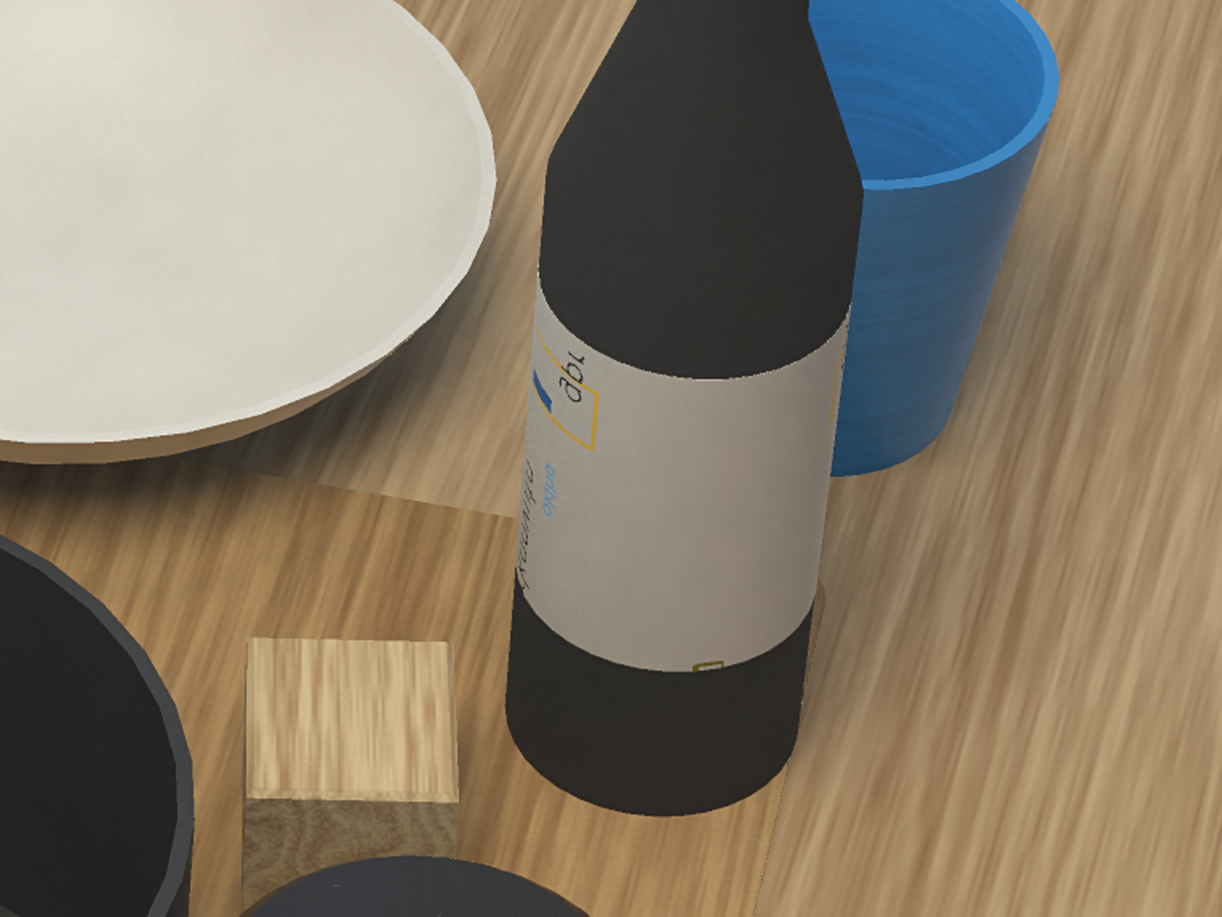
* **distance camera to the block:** 110.3 cm
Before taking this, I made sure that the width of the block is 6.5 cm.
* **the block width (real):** 6.5 cm
